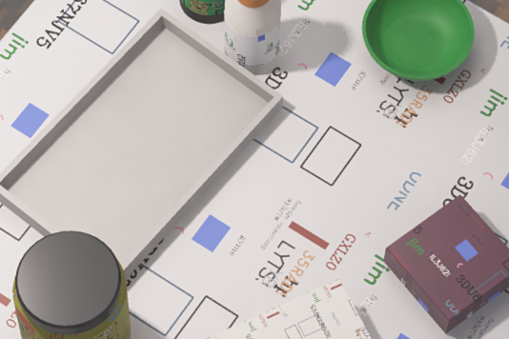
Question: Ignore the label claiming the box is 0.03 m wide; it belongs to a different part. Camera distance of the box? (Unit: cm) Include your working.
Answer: Actual size ~ 8.1 cm
Opposite edges: (414, 296), (491, 230)
Size in pixels = sqrt((491 - 414)**2 + (296 - 230)**2) = 101 px
Focal length ~ 2130 px
Depth = focal length * actual size / size in pixels = 2130 * 8.1 / 101 = 170.8 cm
